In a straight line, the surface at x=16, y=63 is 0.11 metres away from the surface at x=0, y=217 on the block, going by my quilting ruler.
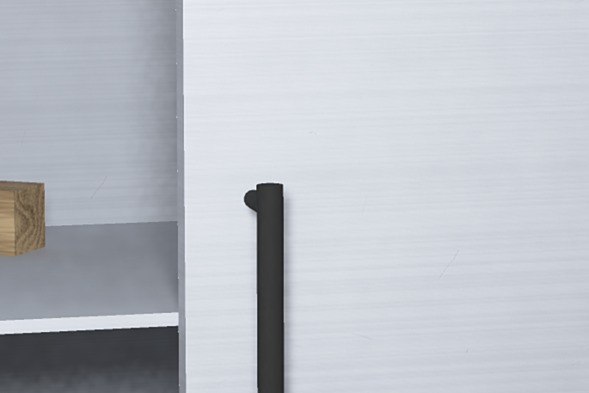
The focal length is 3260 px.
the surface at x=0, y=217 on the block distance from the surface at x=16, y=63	0.11 metres
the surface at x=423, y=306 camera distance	1.41 metres
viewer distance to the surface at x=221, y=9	1.37 metres
